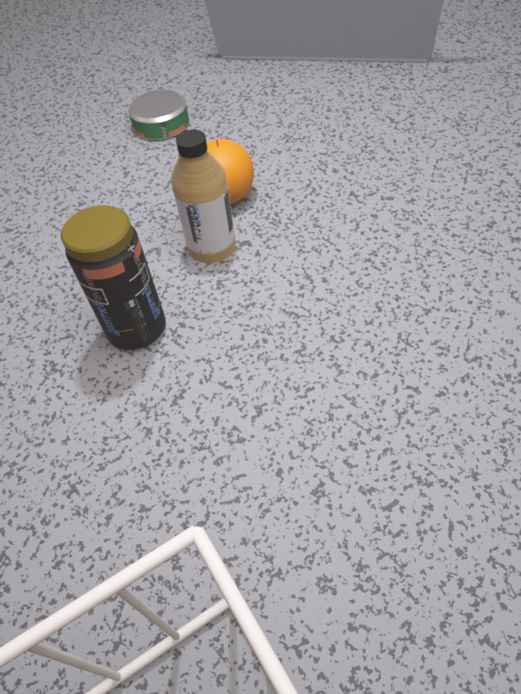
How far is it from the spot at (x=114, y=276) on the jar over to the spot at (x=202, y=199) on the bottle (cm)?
14.2 cm

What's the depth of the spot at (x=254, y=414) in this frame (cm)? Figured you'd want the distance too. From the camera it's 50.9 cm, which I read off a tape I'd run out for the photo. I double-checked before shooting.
50.9 cm

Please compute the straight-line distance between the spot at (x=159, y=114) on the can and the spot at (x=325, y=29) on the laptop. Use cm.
30 cm

